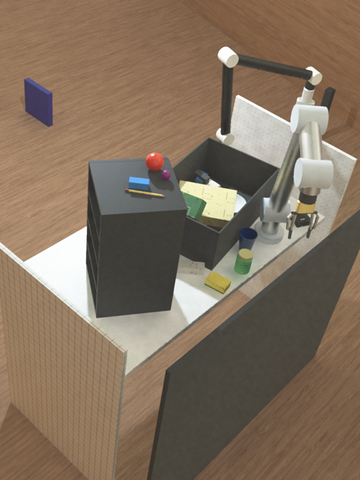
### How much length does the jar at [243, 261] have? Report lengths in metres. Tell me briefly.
Around 0.12 m long.

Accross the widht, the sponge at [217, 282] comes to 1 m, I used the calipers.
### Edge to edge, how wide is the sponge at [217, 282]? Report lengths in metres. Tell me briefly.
That 1 m doesn't fit this picture. I'd estimate 0.07 m.

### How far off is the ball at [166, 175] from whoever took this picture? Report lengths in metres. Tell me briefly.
It's about 2.36 m away.

